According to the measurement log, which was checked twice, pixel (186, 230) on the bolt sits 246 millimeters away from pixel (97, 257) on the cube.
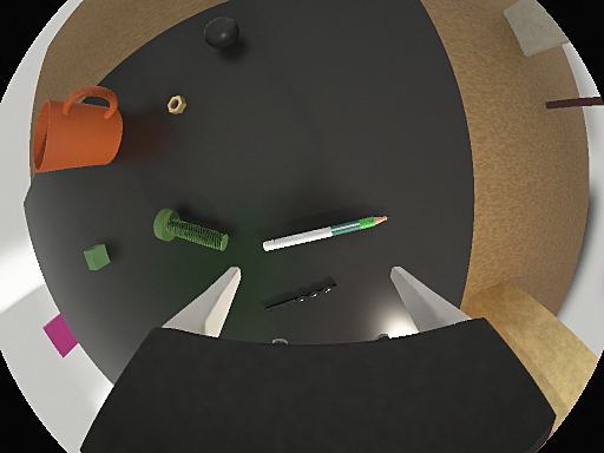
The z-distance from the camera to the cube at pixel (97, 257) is 228 millimeters.
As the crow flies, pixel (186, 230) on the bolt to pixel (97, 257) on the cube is 246 millimeters.
